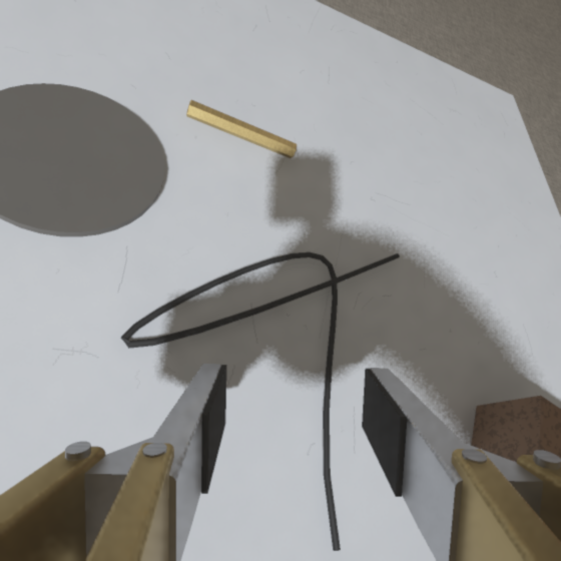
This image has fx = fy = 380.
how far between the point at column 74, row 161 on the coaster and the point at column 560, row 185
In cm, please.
214.2
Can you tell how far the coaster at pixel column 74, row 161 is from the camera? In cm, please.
17.7
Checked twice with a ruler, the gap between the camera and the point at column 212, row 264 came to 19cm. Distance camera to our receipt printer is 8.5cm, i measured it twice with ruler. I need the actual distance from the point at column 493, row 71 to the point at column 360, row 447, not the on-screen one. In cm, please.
247.3
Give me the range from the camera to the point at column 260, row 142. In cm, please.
23.2
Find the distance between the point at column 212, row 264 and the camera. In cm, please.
19
